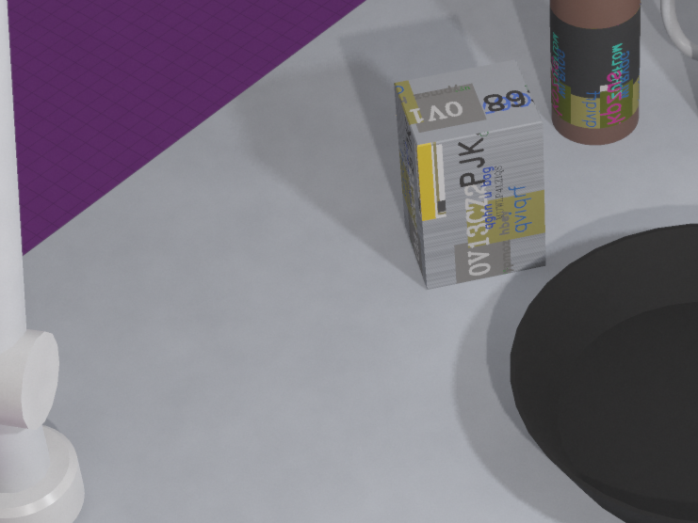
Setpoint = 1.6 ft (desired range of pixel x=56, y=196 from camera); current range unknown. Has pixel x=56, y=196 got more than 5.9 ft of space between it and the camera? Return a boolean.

true

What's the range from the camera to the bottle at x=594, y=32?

4.8 ft

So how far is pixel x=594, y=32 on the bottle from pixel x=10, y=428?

1.5 ft

